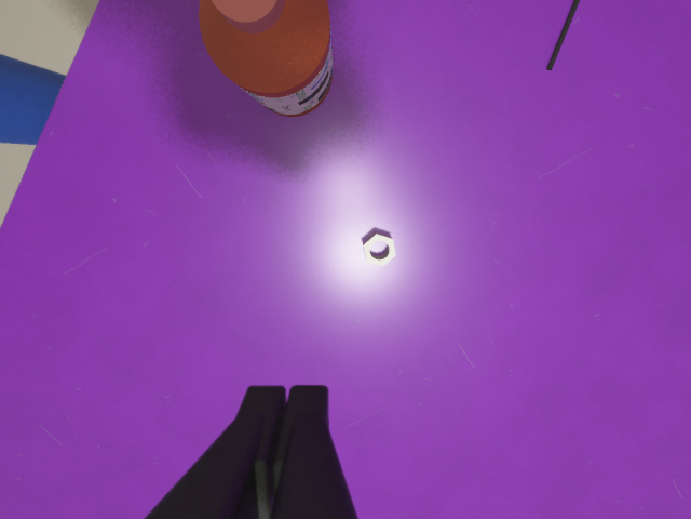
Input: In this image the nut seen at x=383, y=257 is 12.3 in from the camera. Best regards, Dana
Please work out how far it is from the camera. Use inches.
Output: 12.3 in
